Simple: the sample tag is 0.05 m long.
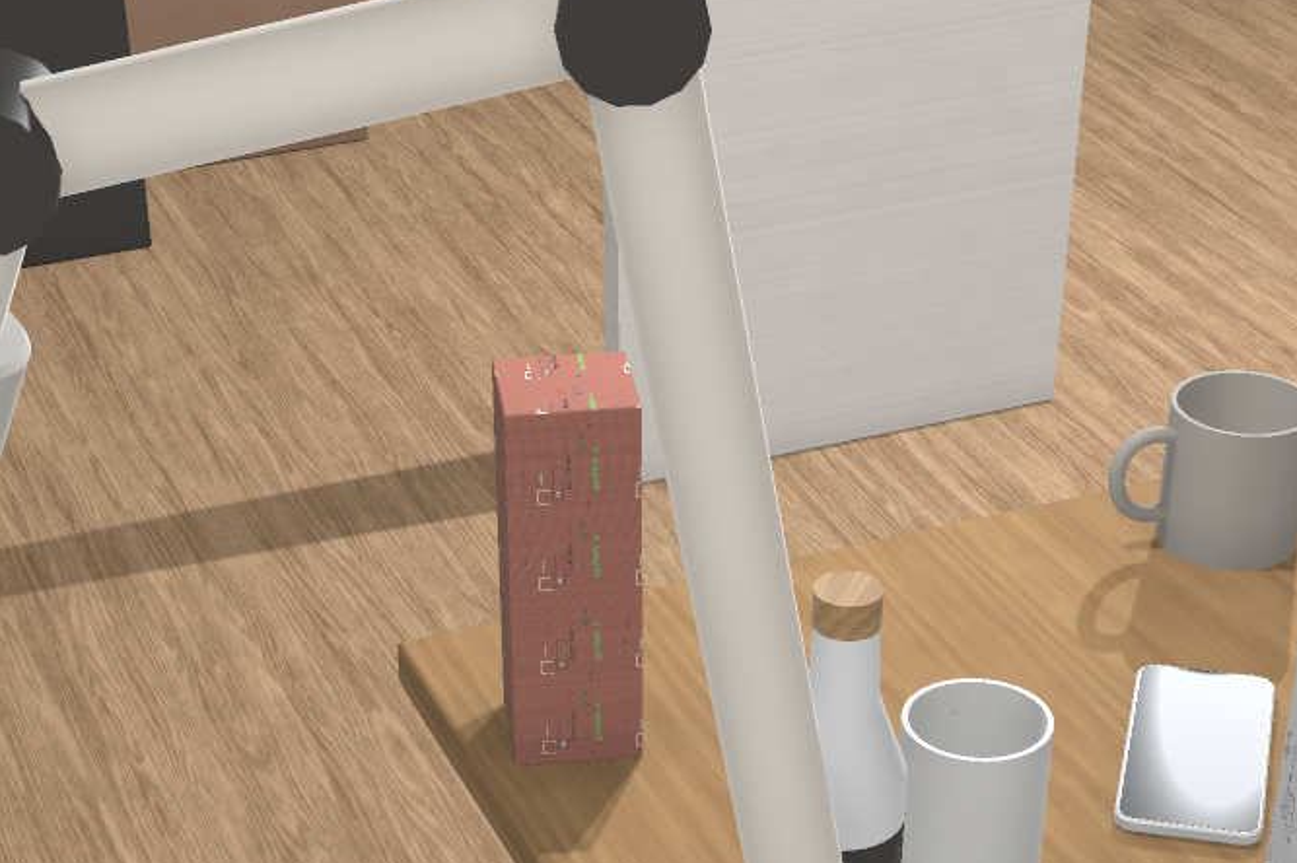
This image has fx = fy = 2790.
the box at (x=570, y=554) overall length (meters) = 0.22
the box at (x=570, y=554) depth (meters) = 1.42
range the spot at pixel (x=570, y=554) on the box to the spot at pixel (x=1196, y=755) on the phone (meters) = 0.35
